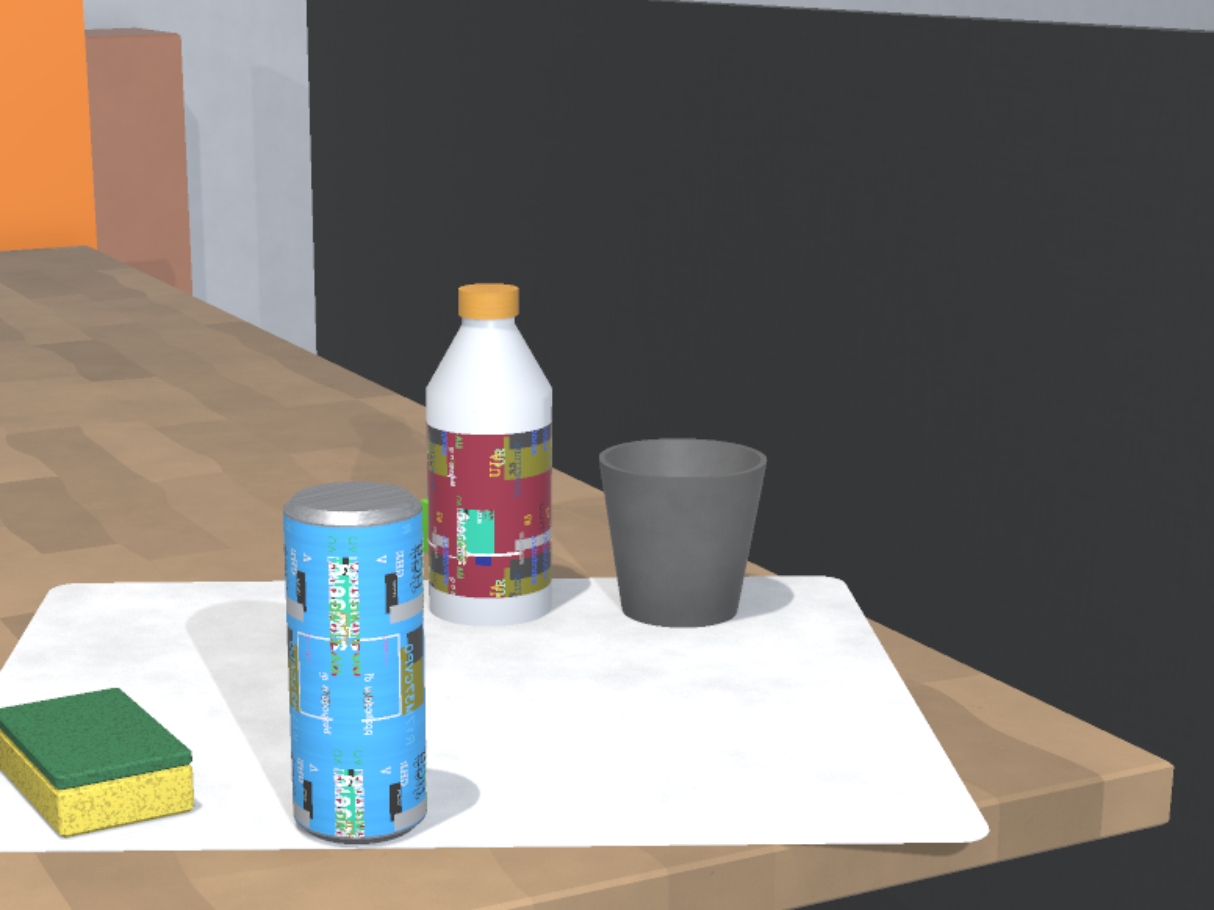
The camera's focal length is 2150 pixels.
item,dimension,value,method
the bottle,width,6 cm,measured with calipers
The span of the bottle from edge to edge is 6 cm.
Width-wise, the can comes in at 5 cm.
